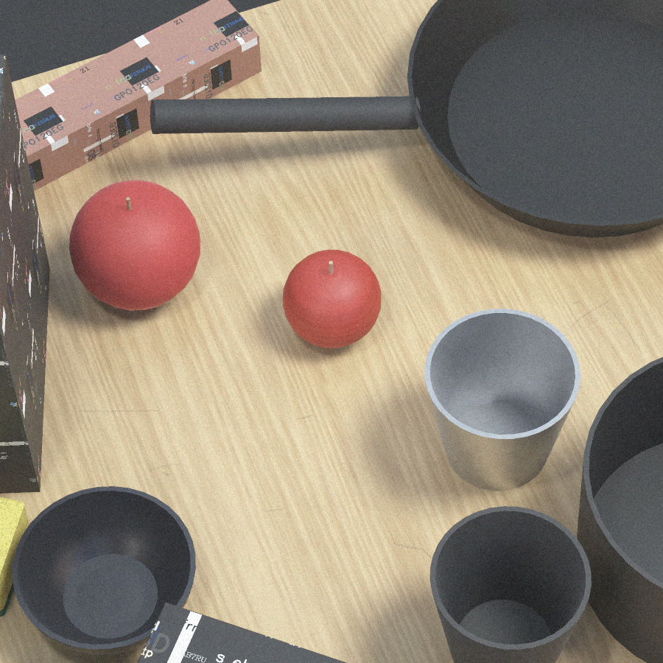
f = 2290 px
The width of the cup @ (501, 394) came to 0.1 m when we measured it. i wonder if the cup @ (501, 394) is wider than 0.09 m Yep
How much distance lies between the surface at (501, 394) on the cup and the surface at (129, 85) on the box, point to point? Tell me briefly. 0.38 m
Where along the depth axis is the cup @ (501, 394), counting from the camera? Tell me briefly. 1.6 m.
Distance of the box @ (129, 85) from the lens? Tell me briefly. It's 1.72 m away.
